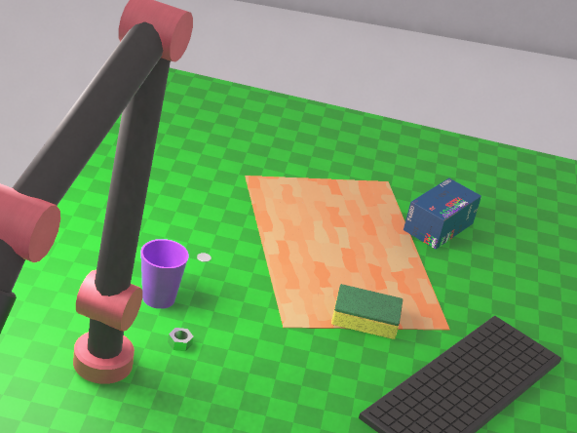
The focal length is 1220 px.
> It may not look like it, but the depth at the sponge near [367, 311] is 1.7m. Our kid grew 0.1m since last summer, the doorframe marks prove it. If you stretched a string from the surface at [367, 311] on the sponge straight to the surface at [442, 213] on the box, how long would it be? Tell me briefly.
I get 0.3m.
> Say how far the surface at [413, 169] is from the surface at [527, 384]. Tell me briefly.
0.5m
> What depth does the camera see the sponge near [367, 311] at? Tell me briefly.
It's 1.7m, as stated.
